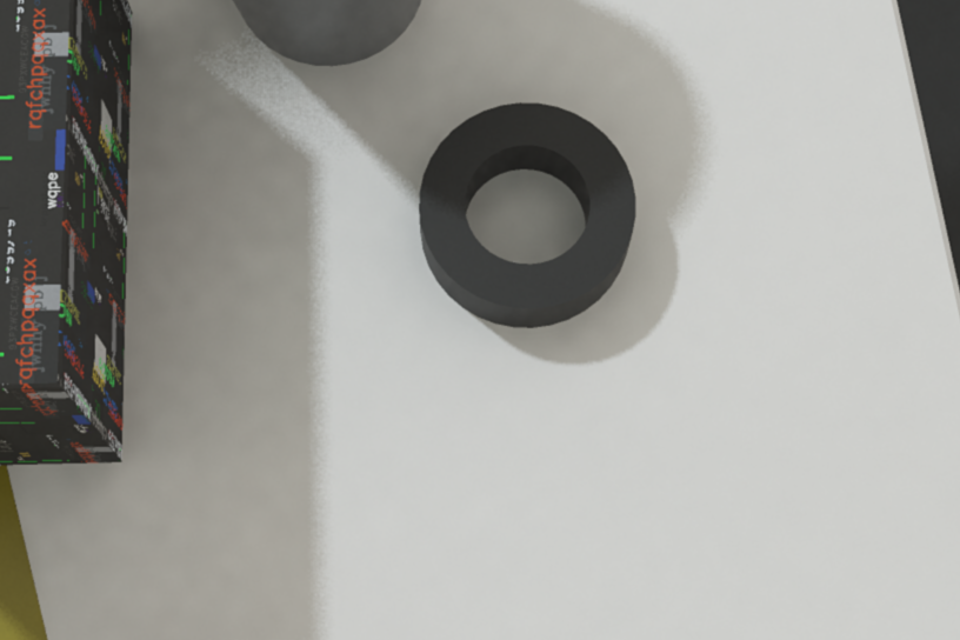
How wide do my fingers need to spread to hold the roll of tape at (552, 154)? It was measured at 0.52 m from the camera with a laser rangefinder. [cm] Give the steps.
Depth = 52.0 cm (given)
Opposite edges: (419, 215), (635, 215)
Apparent span = 635 - 419 = 216 px
Focal length ≈ 2060 px
Actual span = depth × apparent span / focal length = 52.0 × 216 / 2060 = 5.5 cm
